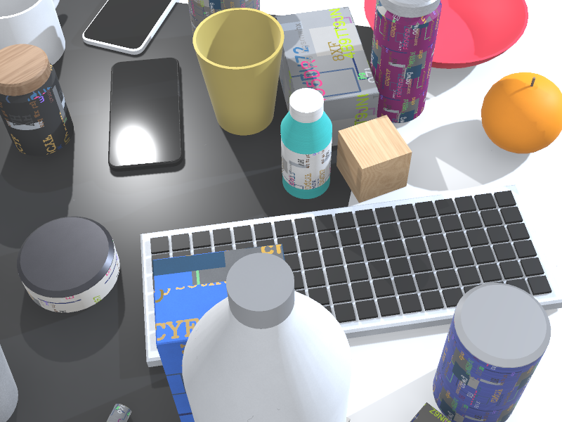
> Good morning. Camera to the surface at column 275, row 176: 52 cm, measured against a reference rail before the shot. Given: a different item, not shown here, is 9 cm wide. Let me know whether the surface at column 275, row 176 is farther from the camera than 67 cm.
No
